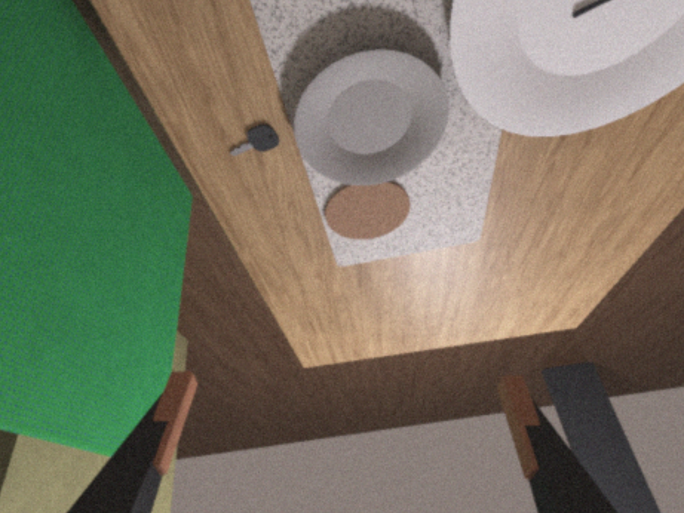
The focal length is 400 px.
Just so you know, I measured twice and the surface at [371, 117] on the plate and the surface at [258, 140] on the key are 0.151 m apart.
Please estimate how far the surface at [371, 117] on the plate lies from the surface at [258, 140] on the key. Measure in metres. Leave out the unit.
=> 0.151
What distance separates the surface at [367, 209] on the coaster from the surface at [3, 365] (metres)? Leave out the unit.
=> 0.704
